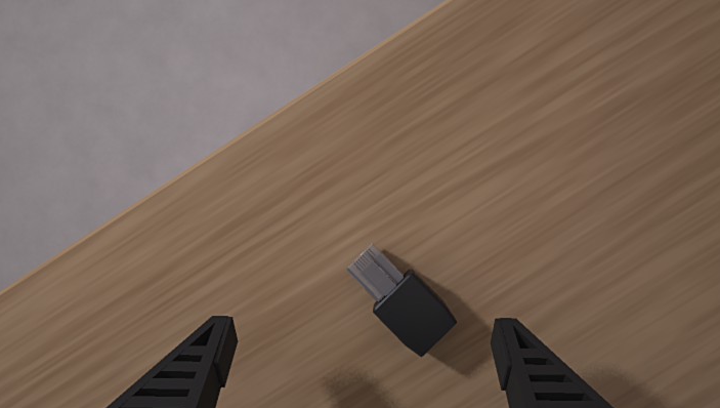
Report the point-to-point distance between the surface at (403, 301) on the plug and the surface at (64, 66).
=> Approx. 91.6 cm
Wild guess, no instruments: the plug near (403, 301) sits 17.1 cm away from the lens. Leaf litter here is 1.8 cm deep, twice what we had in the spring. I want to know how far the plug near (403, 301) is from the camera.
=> Approx. 15.9 cm
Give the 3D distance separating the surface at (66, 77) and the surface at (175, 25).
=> Approx. 21 cm
